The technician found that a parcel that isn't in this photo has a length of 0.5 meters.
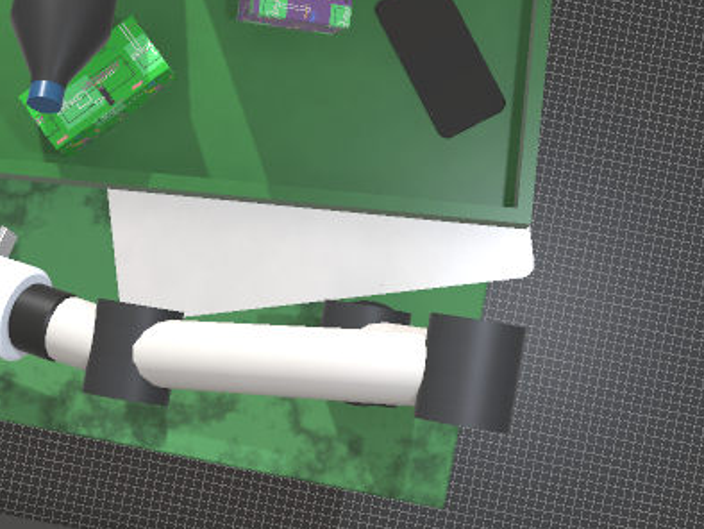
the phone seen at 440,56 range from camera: 1.9 meters.
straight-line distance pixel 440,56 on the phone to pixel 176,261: 0.3 meters.
